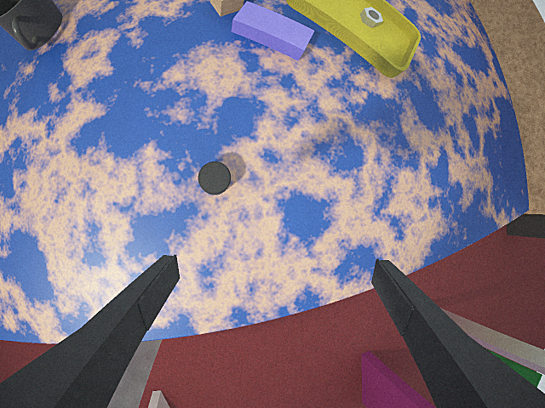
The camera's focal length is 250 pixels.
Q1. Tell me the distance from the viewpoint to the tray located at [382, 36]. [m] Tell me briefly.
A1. The tray located at [382, 36] sits 0.329 metres from the camera.

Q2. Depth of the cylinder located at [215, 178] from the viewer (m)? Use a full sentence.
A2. The distance from the camera to the cylinder located at [215, 178] is 0.251 metres.

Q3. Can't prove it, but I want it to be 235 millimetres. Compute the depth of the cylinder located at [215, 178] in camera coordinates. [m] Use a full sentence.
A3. The distance between the lens and the cylinder located at [215, 178] is 0.251 metres.

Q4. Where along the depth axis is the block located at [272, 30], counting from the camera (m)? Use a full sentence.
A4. Measured from the camera, the block located at [272, 30] is 0.265 metres away.

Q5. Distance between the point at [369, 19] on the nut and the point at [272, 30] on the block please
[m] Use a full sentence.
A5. From the point at [369, 19] on the nut to the point at [272, 30] on the block it is 0.177 metres.

